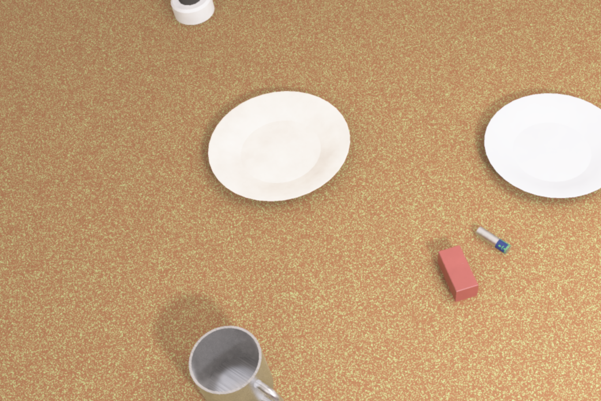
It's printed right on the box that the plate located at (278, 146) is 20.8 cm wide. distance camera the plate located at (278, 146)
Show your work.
Physical span ≈ 20.8 cm, as given
Endpoints: (209, 160), (349, 132)
Span in pixels = √((349 − 209)² + (160 − 132)²) = 143 px
Focal length ≈ 740 px
Depth = focal length × physical span ÷ span in pixels = 740 × 20.8 ÷ 143 = 107.6 cm
